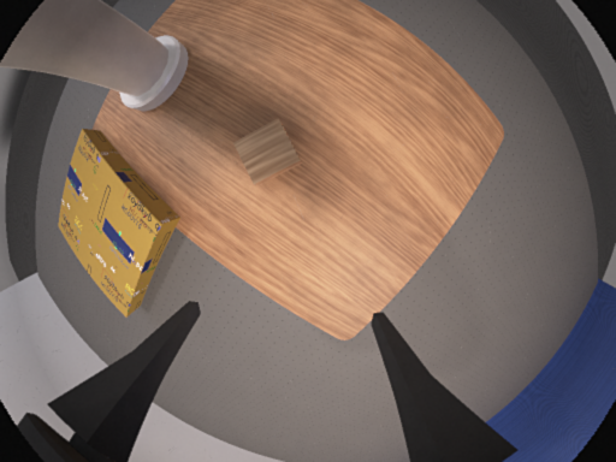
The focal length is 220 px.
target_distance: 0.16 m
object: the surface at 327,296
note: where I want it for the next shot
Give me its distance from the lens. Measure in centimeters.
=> about 21 cm
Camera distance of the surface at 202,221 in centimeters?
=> about 19.5 cm
